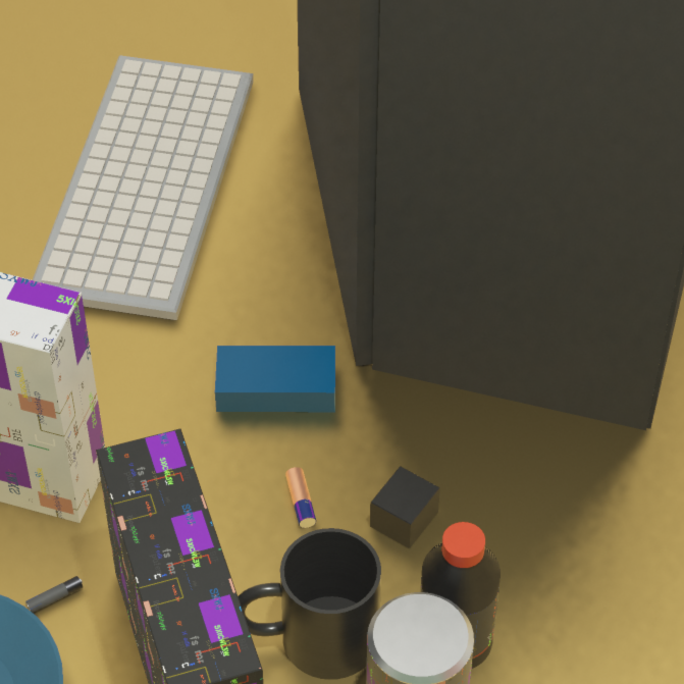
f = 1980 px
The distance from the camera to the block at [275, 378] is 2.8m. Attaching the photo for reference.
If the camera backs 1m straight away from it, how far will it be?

3.8m

